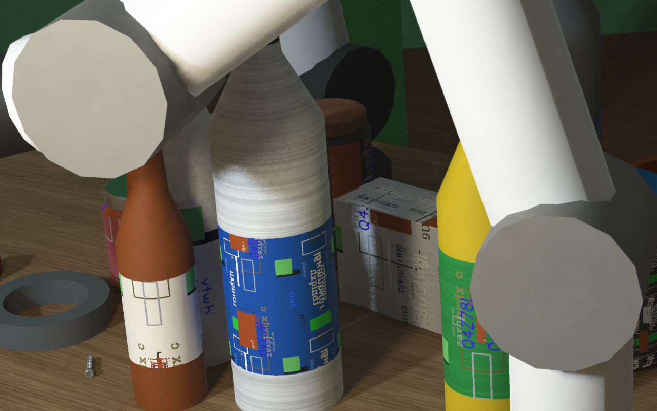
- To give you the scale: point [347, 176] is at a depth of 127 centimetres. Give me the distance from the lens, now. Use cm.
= 127
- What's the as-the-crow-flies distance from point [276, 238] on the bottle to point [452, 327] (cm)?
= 13
